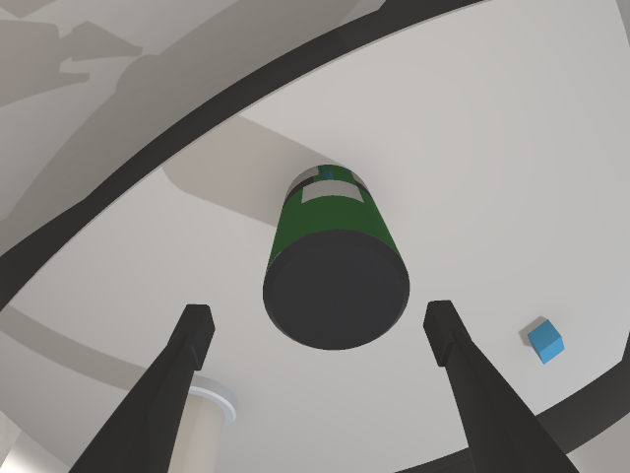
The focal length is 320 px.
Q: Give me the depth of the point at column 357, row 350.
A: 12.4 in
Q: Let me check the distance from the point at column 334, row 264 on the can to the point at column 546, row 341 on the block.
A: 12.6 in
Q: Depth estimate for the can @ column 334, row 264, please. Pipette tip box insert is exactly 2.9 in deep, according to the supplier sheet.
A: 5.1 in
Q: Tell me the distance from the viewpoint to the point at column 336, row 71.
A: 8 in
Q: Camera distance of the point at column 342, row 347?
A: 5.9 in
